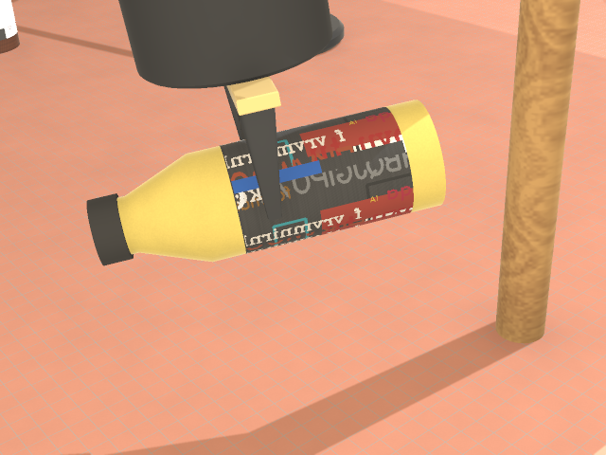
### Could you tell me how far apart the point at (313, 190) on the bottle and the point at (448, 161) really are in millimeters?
About 363 mm

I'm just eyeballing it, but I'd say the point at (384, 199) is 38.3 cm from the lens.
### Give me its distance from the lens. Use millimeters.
About 389 mm

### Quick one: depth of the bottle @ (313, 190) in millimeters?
About 380 mm

